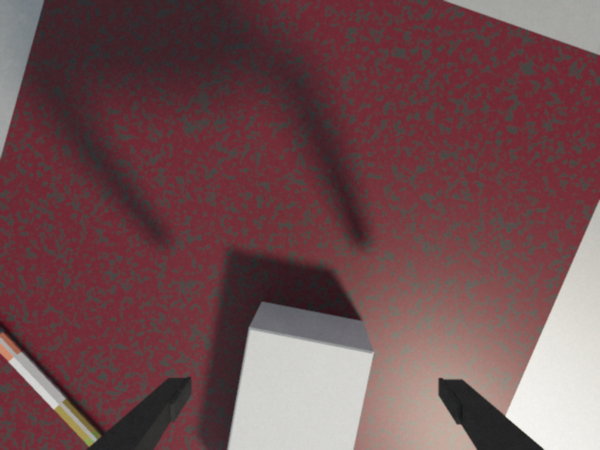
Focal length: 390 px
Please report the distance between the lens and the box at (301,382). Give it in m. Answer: 0.164
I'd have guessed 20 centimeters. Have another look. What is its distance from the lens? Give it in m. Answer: 0.164
